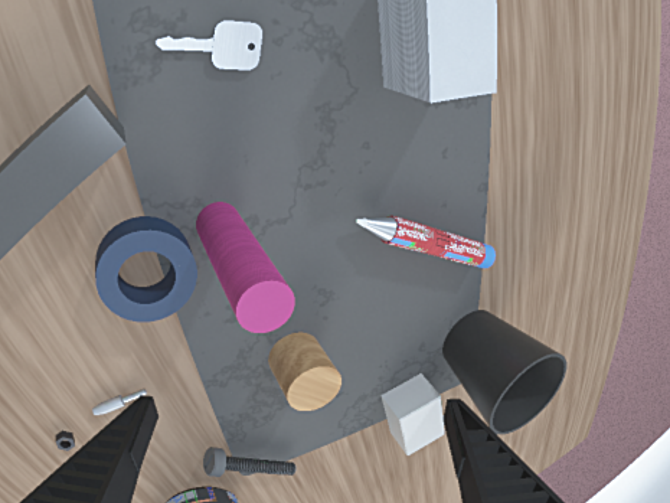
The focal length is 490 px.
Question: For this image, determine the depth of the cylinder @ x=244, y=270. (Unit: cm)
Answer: 20.3

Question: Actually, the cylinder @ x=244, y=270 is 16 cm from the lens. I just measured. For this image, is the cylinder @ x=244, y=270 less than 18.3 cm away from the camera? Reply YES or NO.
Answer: YES.

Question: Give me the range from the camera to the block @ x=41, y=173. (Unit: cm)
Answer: 14.5

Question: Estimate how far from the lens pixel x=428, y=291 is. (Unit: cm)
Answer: 29.1

